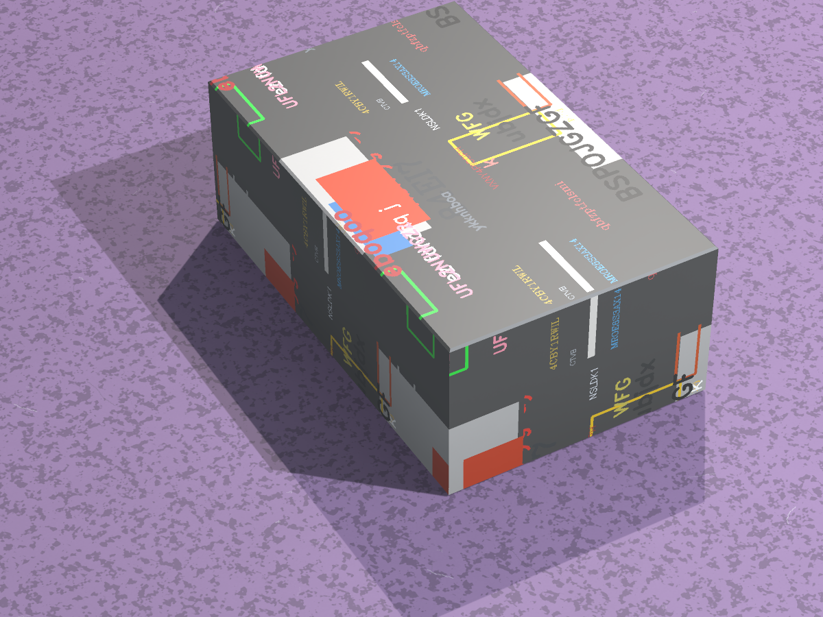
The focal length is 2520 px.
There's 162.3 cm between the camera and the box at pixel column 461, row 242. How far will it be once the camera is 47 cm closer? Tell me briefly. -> That comes to 115.3 cm.
